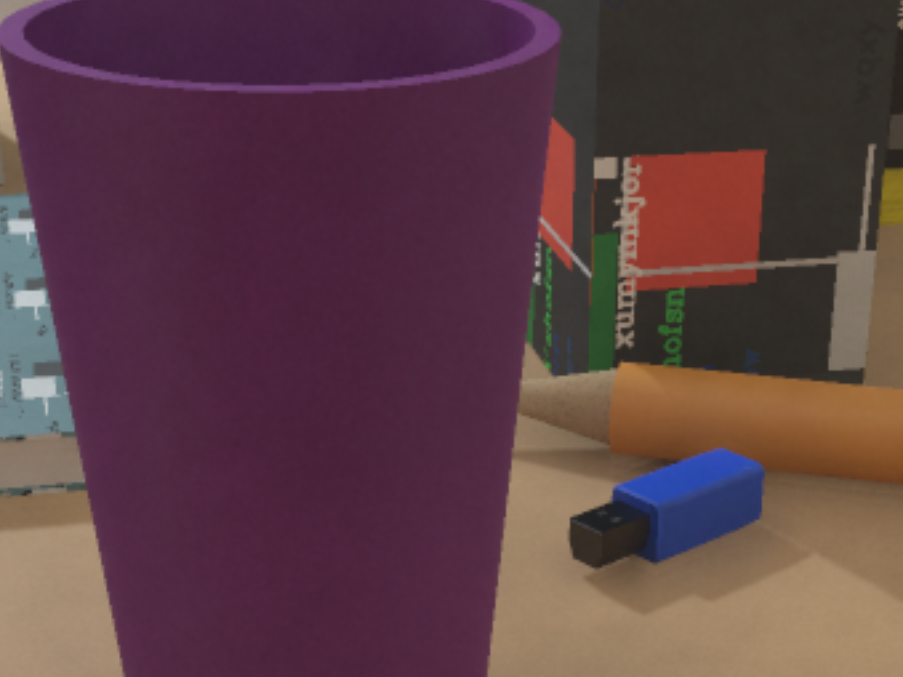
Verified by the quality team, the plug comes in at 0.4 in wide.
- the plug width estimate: 0.4 in
